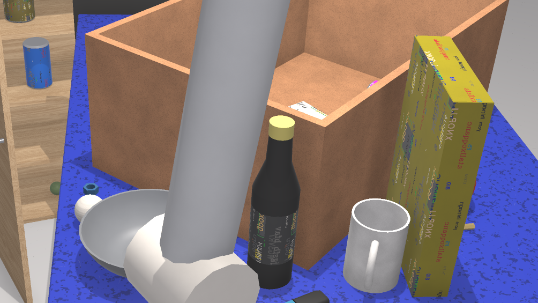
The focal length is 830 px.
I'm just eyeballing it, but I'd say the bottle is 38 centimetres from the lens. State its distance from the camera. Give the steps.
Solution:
Real span ≈ 5.8 cm
Opposite edges: (251, 200), (298, 203)
Span in the image = √((298 - 251)² + (203 - 200)²) = 47 px
Depth = focal length × real span / span in the image = 830 × 5.8 / 47 = 102.4 cm
